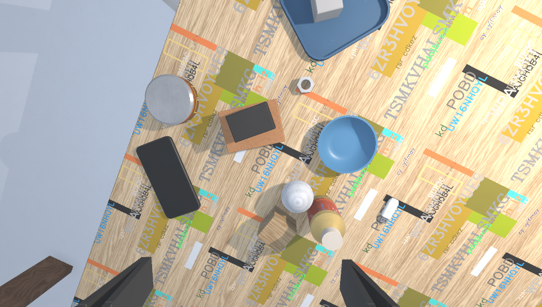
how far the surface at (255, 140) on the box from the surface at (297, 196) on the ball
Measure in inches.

5 inches

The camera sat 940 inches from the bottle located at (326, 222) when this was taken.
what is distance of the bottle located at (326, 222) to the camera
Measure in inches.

Roughly 14 inches. The 940 inches figure must have the wrong number or unit.

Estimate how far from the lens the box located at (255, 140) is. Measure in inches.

16 inches

